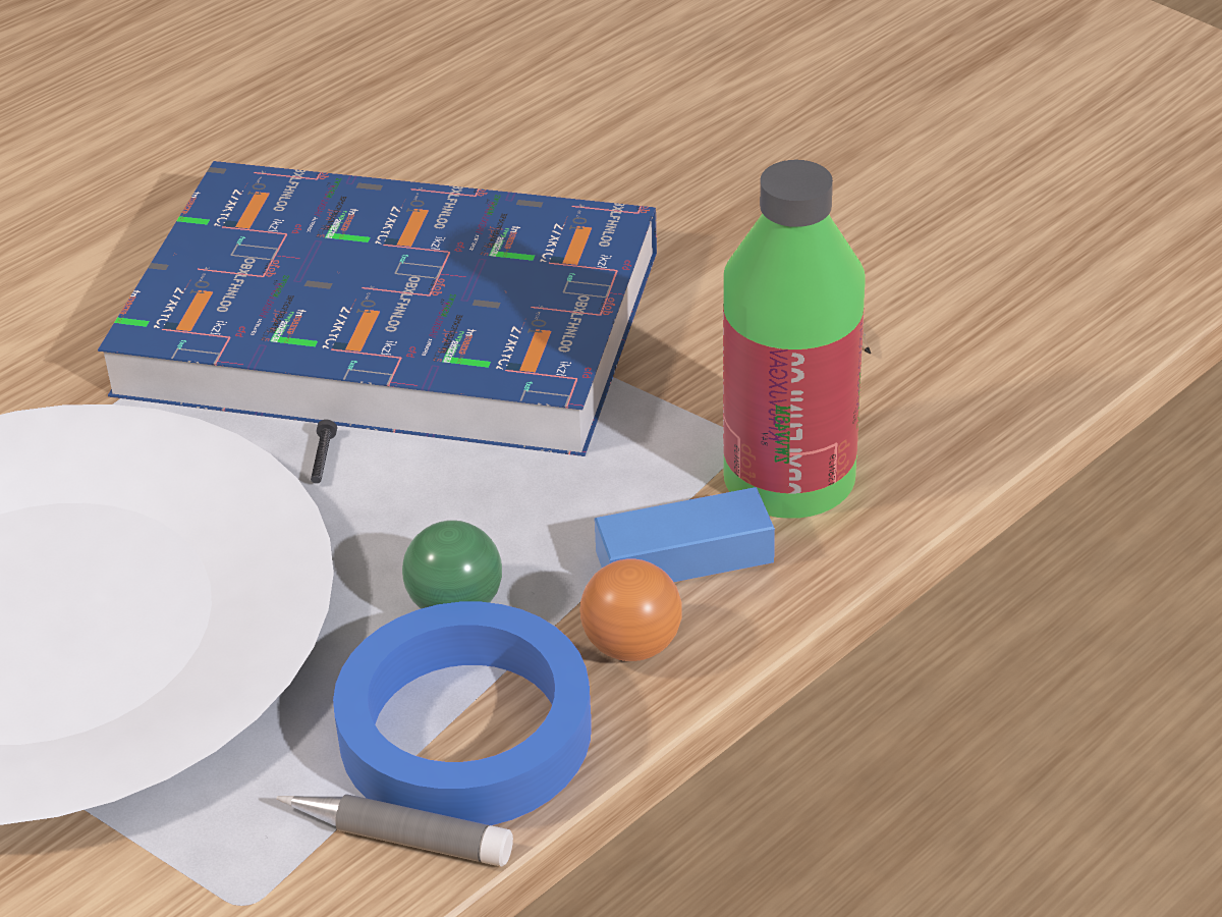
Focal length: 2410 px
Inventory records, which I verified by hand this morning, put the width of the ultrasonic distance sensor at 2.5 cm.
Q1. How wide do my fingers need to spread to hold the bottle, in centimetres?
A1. Probably around 6 cm.

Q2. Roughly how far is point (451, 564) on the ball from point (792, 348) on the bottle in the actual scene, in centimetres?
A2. Close to 17 cm.

